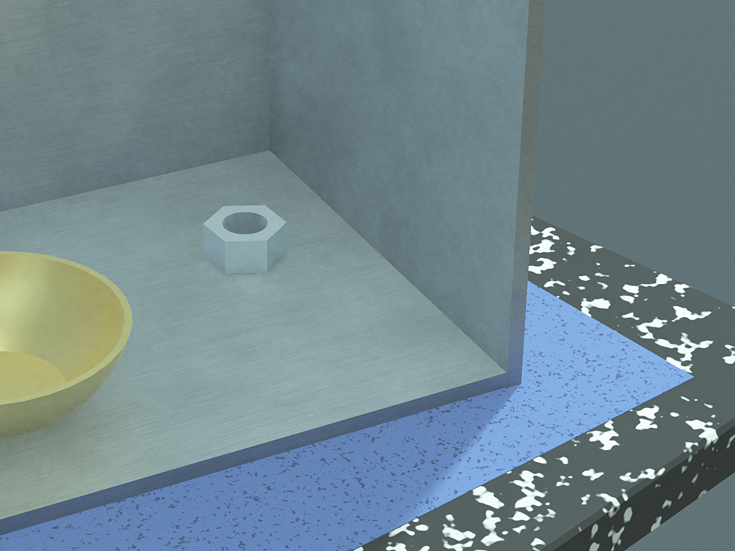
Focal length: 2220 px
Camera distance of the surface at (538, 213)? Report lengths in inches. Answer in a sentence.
Seen from the camera, the surface at (538, 213) lies at a depth of 116.4 in.

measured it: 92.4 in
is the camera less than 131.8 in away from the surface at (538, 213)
yep

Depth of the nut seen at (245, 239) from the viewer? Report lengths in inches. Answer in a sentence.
The depth of the nut seen at (245, 239) is 30.4 in.

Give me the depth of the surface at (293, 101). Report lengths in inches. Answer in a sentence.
The range from the camera to the surface at (293, 101) is 32.7 in.

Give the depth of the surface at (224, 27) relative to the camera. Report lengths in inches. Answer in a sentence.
The z-distance from the camera to the surface at (224, 27) is 32.4 in.

